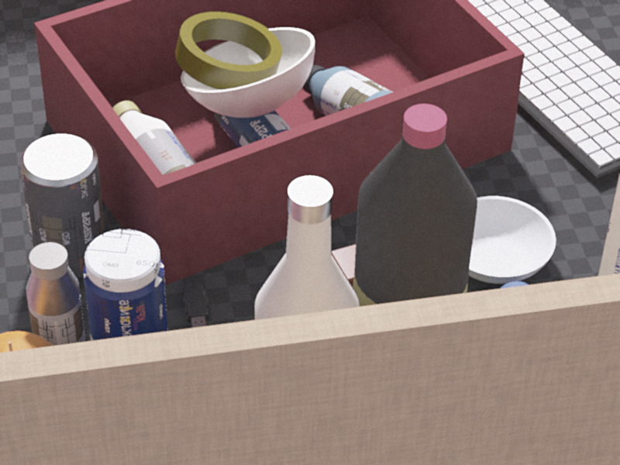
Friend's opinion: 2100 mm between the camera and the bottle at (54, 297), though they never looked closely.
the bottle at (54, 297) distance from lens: 1304 mm
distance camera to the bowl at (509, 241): 1484 mm
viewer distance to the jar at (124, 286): 1259 mm
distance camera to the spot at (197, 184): 1380 mm
